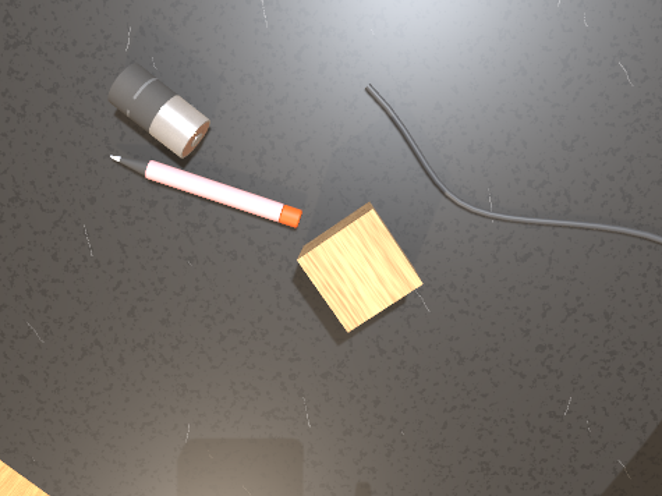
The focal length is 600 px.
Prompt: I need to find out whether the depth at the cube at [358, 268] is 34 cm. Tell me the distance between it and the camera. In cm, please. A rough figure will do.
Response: Around 39 cm

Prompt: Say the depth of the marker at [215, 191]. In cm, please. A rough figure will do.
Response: Around 43 cm

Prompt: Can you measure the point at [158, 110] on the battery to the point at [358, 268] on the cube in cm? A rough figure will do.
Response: Around 17 cm

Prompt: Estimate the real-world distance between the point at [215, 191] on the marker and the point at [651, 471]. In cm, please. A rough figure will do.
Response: Around 40 cm

